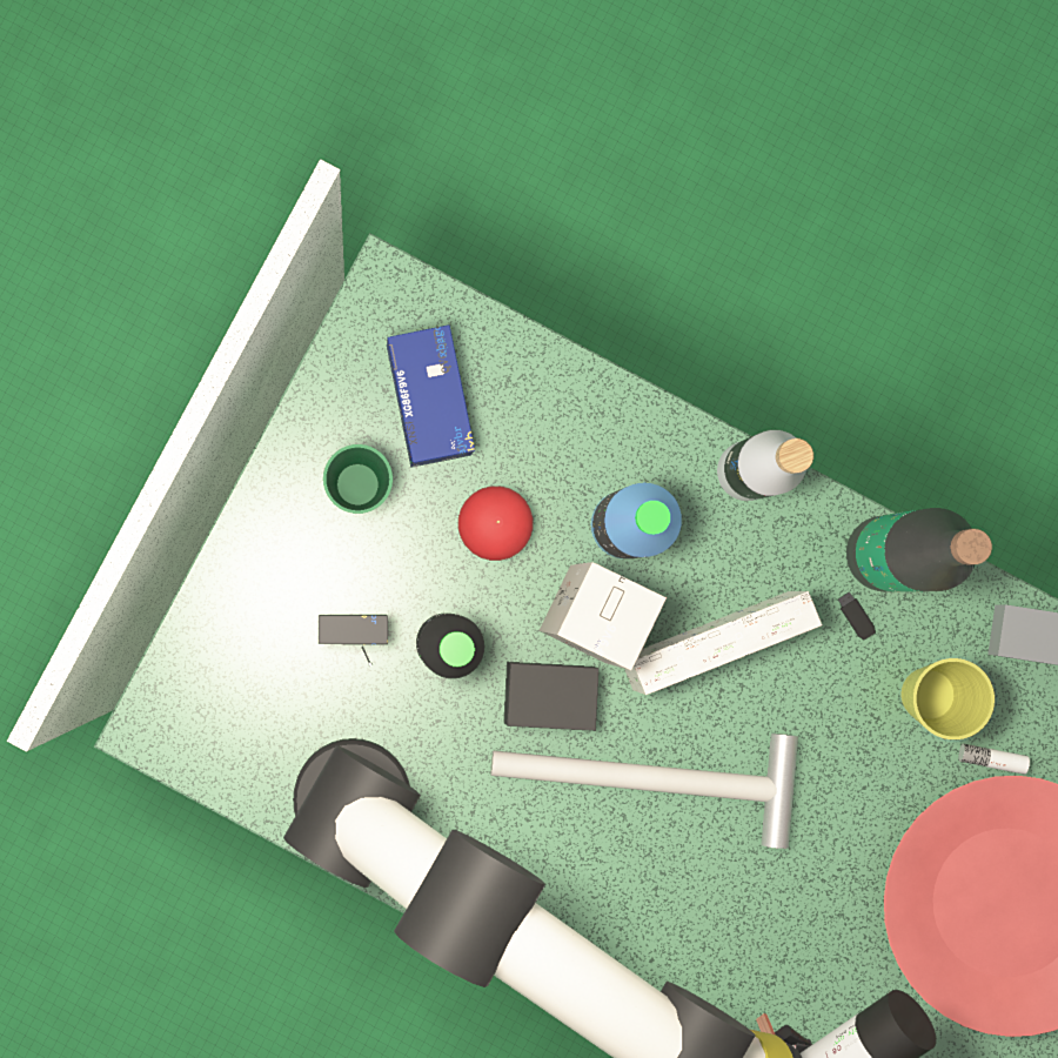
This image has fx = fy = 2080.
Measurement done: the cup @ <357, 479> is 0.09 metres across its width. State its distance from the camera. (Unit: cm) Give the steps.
Real span = 9.0 cm (your figure)
Edge pixels: (323, 479), (392, 479)
Span in the image = 392 - 323 = 69 px
Depth = focal length · real span / span in the image = 2080 · 9.0 / 69 = 271.3 cm
